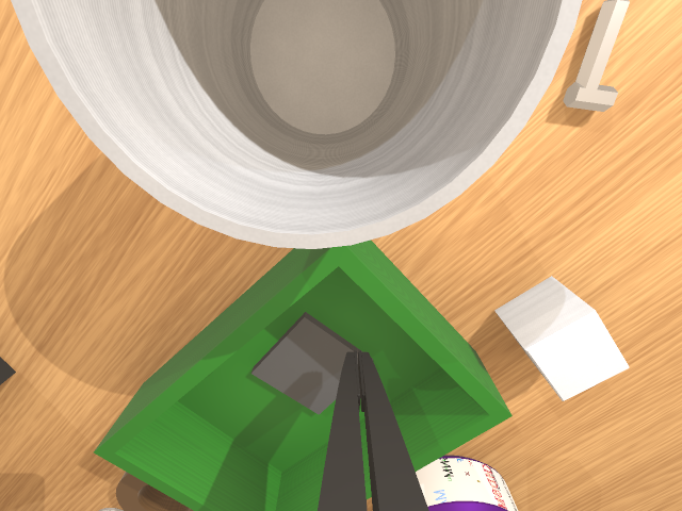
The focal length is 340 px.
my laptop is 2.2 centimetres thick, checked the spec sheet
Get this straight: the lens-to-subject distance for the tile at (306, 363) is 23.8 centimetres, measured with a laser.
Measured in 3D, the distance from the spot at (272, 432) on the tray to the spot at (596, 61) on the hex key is 31.5 centimetres.
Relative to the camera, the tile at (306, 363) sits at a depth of 23.8 centimetres.
